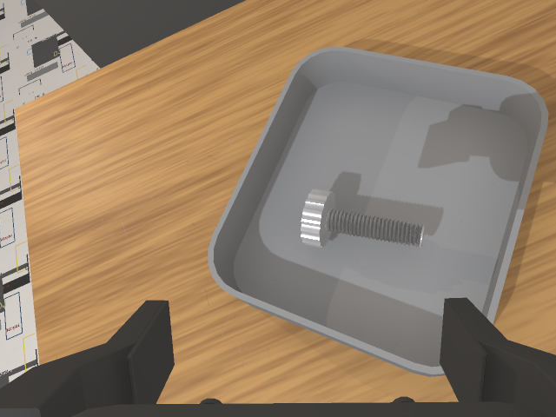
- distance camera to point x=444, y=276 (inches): 11.2
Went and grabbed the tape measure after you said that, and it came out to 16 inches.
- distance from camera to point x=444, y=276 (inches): 16
